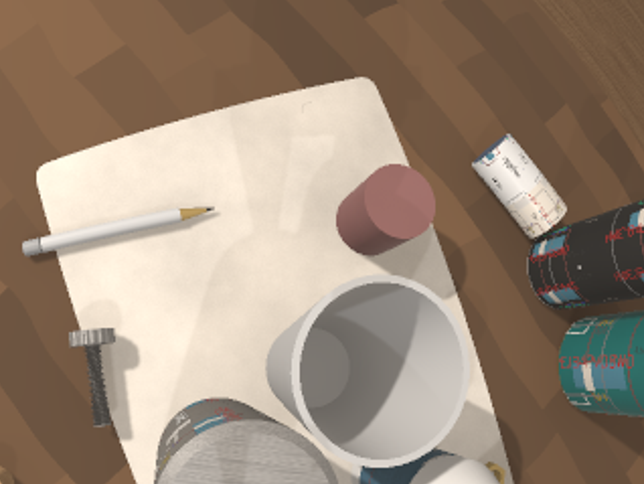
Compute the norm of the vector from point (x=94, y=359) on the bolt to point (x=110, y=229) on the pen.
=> 7 centimetres
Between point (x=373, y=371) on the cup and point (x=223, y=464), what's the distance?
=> 12.6 centimetres
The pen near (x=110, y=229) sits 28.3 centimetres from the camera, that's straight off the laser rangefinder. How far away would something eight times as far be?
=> 226.4 centimetres
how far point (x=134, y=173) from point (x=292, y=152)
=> 9.2 centimetres
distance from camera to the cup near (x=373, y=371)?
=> 27.9 centimetres
